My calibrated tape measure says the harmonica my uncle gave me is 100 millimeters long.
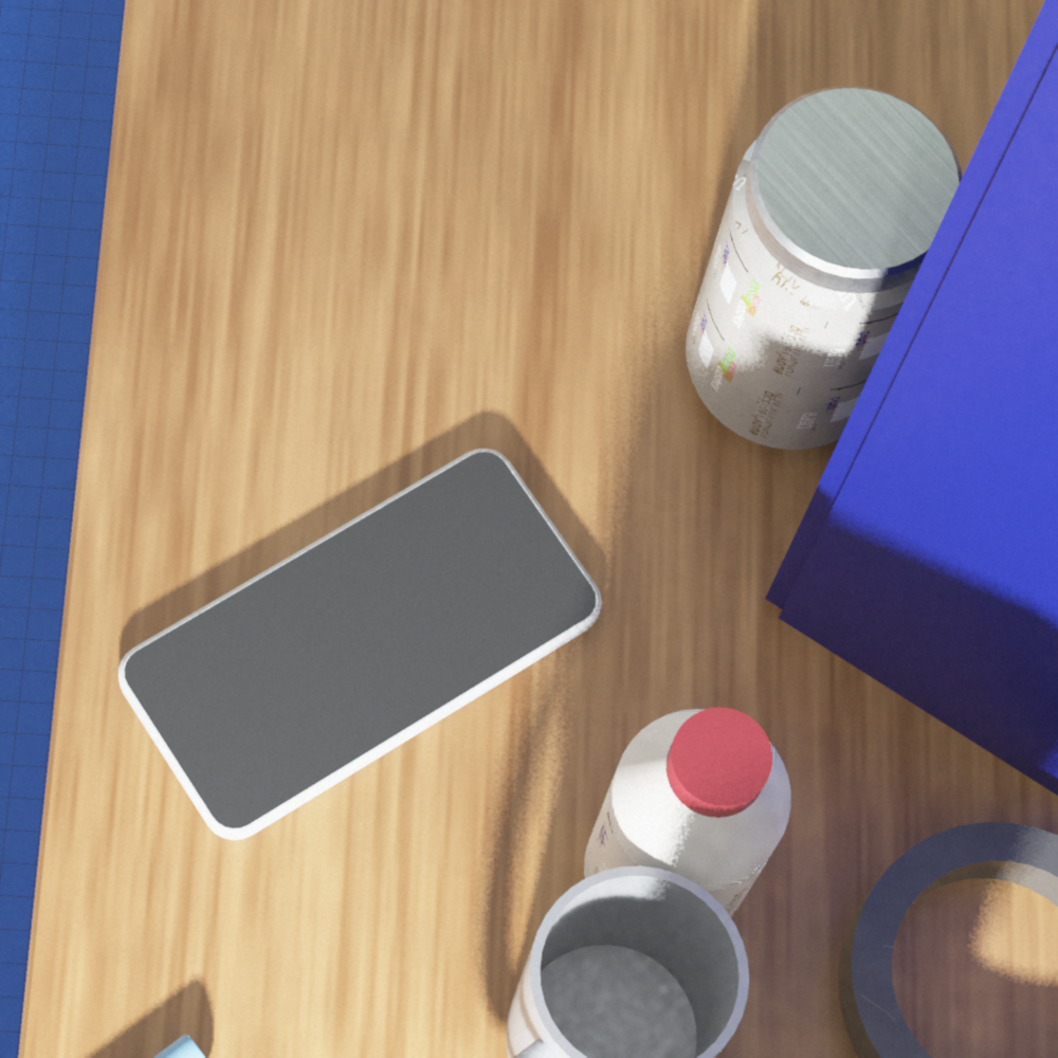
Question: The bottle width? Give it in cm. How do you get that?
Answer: Distance: about 88.0 cm
Edge pixels: (612, 780), (785, 827)
Span in pixels = sqrt((785 - 612)^2 + (827 - 780)^2) = 179 px
Focal length: about 2890 px
Physical span = distance * span in pixels / focal length = 88.0 * 179 / 2890 = 5.5 cm
